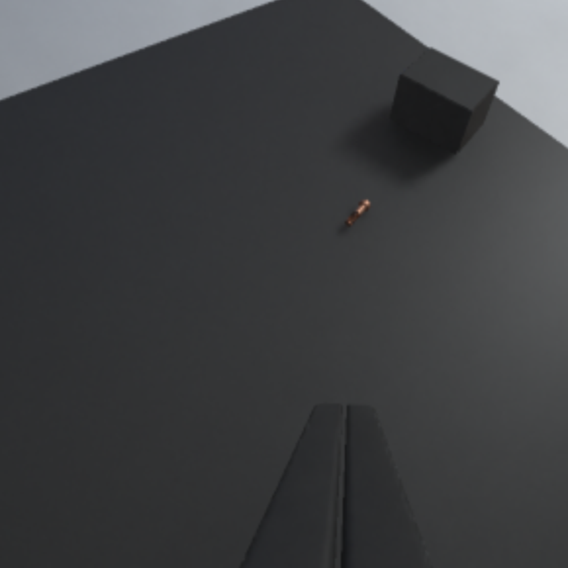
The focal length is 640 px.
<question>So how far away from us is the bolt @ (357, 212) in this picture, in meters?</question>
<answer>Around 0.324 m.</answer>
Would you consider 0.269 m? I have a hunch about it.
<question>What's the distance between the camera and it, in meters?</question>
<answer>Around 0.324 m.</answer>
